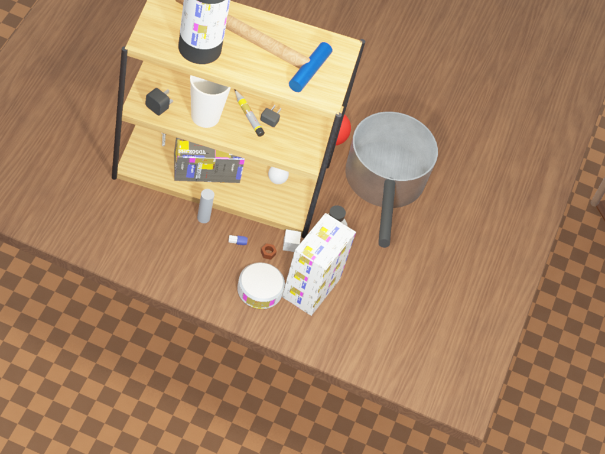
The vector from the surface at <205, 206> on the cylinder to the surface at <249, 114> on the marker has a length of 0.2 metres.
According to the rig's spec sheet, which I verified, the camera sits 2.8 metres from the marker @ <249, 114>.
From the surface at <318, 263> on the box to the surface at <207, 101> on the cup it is 0.38 metres.
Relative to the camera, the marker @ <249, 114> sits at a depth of 2.8 metres.
